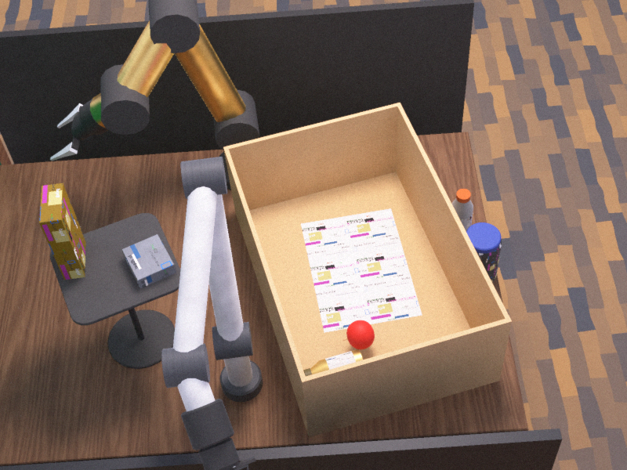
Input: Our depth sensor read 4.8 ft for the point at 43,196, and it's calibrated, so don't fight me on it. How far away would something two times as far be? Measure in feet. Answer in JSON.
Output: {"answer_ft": 9.6}
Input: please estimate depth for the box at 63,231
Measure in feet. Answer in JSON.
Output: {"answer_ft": 4.8}
